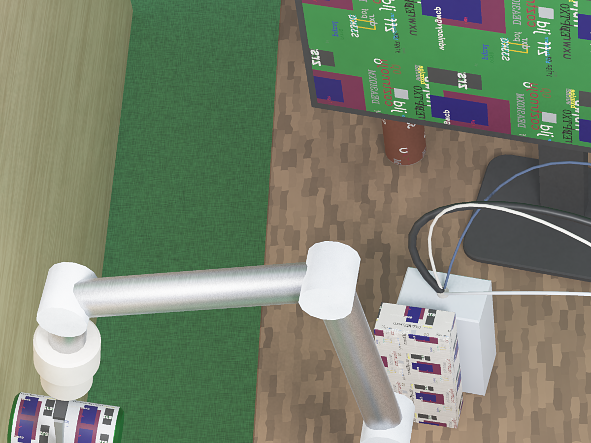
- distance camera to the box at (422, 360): 2.54 m.
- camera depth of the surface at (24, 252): 3.08 m.
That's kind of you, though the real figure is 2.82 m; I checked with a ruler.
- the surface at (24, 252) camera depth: 2.82 m.
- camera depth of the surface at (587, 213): 2.57 m.
